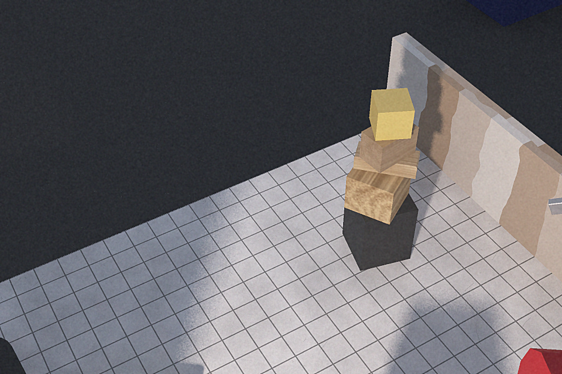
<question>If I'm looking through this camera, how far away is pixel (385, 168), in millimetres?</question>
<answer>716</answer>
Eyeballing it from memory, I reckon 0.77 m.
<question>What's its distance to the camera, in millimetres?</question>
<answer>716</answer>
